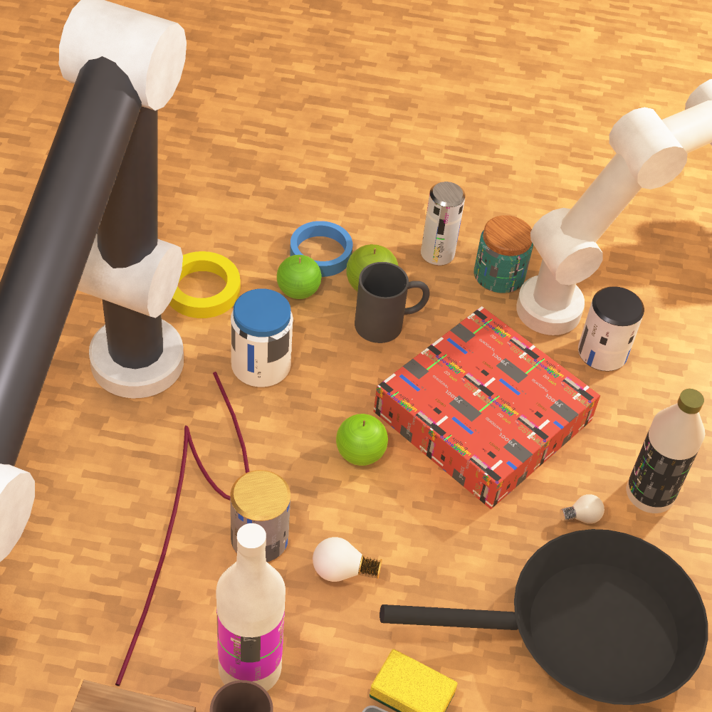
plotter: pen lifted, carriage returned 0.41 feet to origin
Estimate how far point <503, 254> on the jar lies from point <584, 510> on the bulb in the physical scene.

About 1.4 feet, straight-line.

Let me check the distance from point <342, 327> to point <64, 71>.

I'd say 2 feet.

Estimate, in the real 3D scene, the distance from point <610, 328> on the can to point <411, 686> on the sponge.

Somewhere around 1.9 feet.

